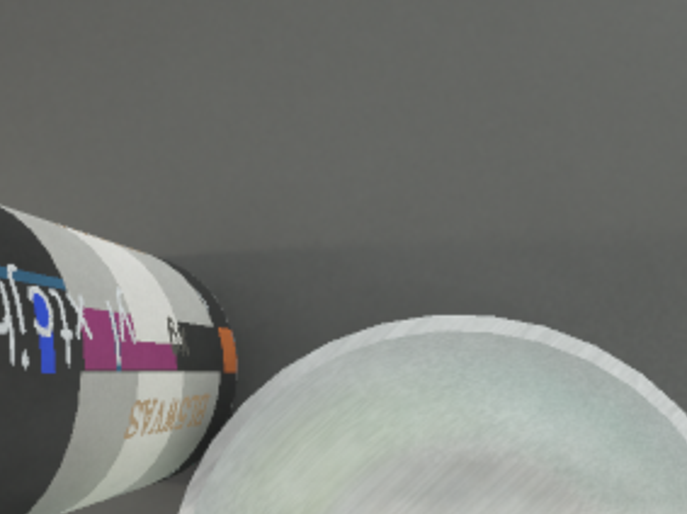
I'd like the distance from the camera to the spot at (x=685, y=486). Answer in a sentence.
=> The depth is 141 millimetres.
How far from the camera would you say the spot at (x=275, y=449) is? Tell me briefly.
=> 160 millimetres, roughly.
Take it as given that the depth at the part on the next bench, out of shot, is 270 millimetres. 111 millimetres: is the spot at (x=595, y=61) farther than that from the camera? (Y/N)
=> Y
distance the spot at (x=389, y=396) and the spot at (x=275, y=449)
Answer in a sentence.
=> I get 26 millimetres.
